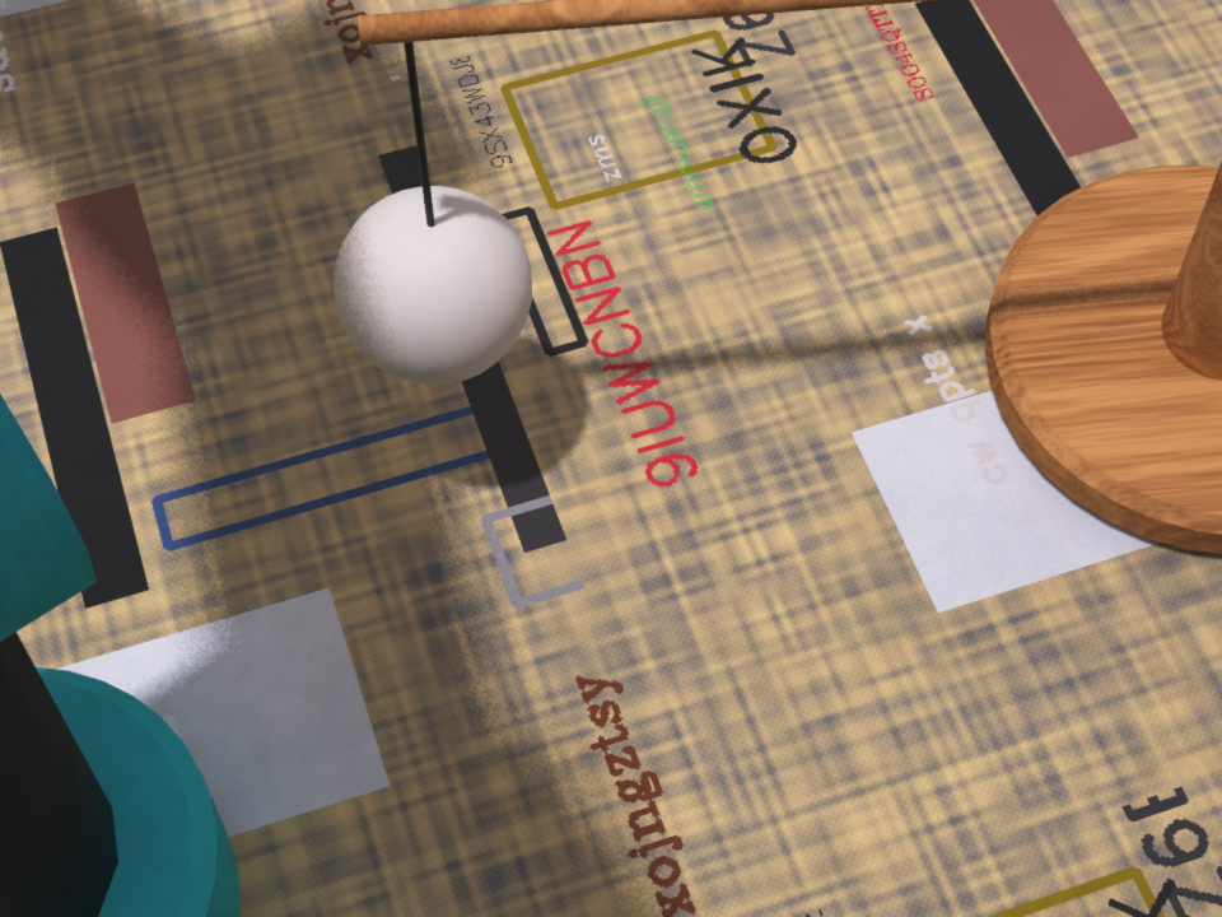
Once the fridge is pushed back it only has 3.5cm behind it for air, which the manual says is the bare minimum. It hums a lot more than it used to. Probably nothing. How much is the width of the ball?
3.9cm.
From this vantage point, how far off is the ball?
39.2cm.
